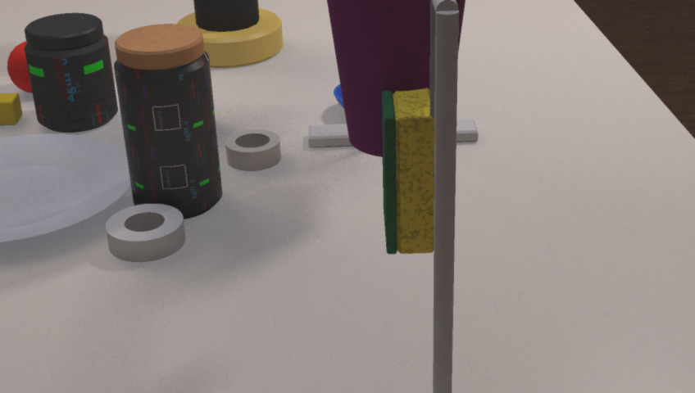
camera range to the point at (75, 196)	36 inches
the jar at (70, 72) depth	39.8 inches
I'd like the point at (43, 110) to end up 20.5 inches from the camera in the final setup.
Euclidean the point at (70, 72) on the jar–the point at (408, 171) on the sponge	21.2 inches
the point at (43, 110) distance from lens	40.8 inches
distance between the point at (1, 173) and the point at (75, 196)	3.6 inches
